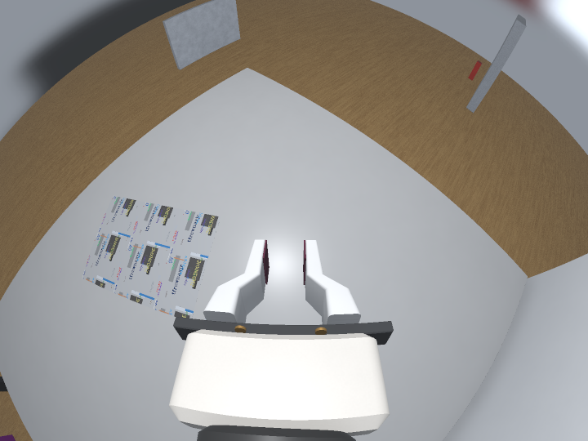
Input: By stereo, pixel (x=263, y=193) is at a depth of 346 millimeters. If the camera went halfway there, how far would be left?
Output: 173 millimeters.
